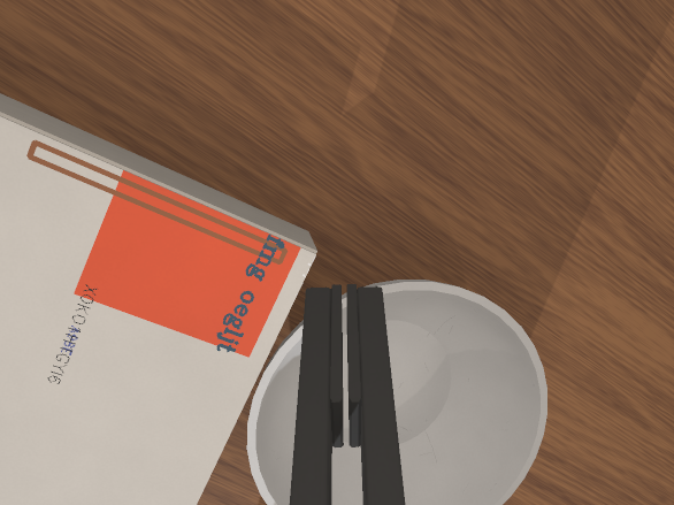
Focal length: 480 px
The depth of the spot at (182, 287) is 5.9 inches.
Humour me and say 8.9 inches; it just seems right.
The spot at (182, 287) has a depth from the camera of 5.9 inches.
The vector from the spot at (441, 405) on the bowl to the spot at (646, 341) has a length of 4.1 inches.
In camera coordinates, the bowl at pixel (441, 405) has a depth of 8.2 inches.
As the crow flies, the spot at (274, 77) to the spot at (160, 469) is 5.6 inches.
